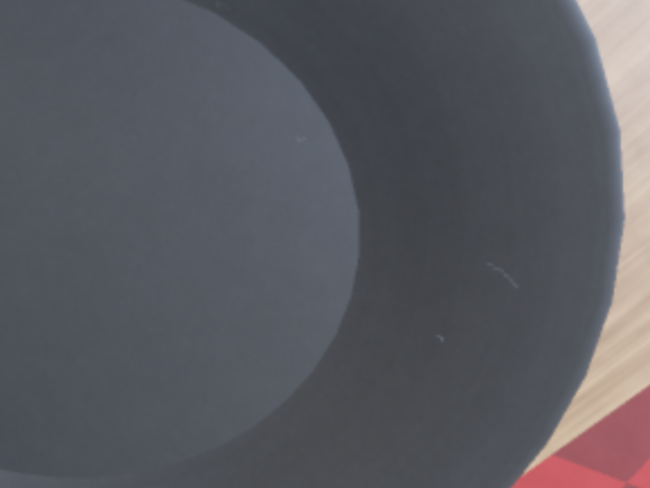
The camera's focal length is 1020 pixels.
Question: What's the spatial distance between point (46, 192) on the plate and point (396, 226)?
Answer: Looks like 2.6 in.

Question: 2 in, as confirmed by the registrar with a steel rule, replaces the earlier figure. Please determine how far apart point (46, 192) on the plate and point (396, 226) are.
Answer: You said it's 2 in.

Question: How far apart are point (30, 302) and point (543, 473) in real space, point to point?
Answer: It comes to 3.9 in.

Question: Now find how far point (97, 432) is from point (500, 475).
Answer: I get 2.6 in.

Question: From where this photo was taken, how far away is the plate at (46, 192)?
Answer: The depth is 5.6 in.

